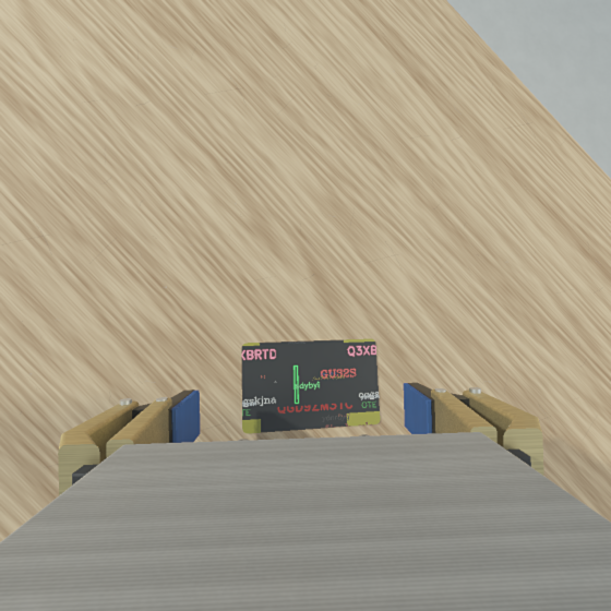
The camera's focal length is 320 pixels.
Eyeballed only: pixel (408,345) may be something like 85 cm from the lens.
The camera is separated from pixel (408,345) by 21 cm.
